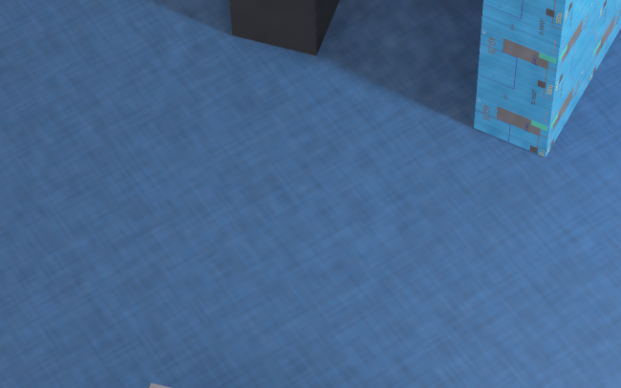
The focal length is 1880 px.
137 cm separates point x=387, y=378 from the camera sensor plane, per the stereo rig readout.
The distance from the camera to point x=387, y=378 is 137 cm.
